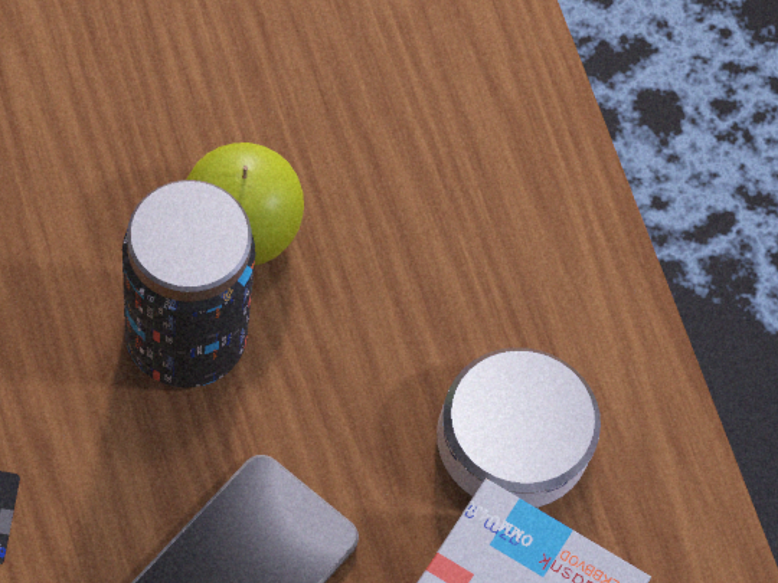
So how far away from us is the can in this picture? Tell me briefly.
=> 111.8 centimeters.
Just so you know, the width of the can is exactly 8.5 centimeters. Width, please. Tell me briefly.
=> According to the information above, 8.5 centimeters.
